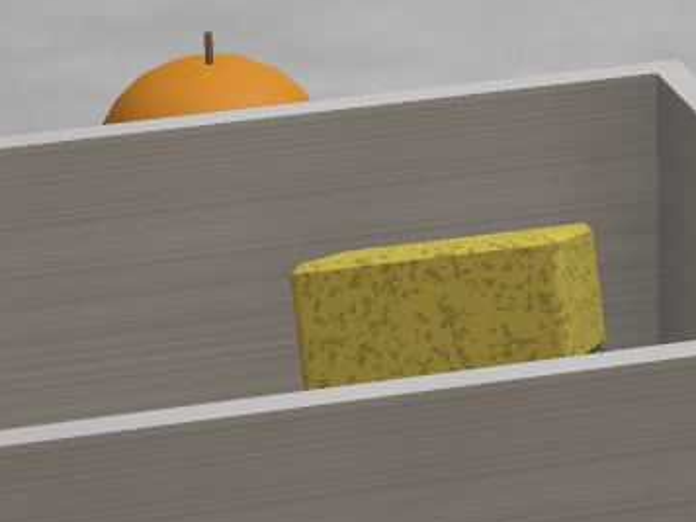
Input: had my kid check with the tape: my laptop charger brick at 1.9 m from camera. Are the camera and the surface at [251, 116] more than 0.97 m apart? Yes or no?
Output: yes
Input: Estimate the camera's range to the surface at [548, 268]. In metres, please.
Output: 1.13
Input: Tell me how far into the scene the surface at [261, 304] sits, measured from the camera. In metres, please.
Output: 1.27
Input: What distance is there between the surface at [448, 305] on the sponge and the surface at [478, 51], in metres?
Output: 0.54
